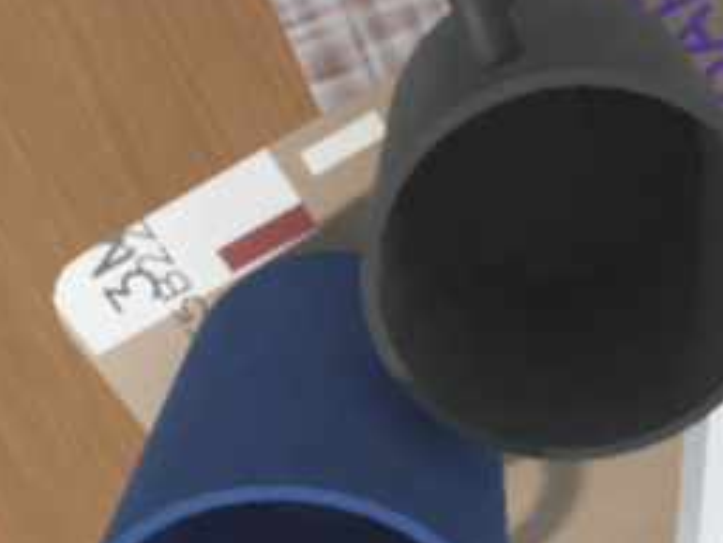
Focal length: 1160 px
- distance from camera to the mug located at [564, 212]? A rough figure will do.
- 29 cm.
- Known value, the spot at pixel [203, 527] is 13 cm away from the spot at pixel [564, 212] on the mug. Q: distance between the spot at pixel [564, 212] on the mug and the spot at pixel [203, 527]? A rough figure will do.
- 13 cm.
